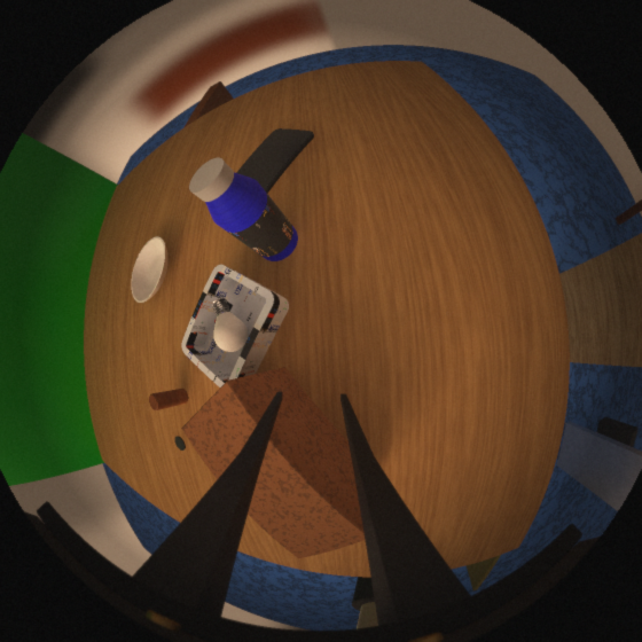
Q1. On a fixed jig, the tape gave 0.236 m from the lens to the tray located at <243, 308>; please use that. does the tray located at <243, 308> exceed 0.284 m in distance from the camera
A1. nope

